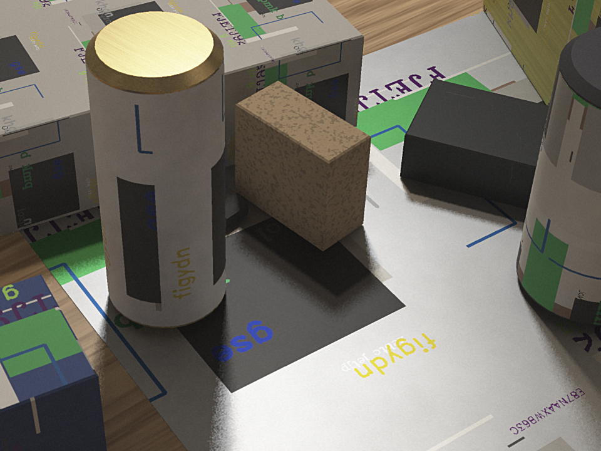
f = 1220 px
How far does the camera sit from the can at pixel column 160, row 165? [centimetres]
47 centimeters
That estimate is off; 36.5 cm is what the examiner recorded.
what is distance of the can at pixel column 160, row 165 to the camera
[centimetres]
36.5 centimeters
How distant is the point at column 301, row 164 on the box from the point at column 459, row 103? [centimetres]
8.6 centimeters
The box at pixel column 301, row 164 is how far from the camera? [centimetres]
43.1 centimeters
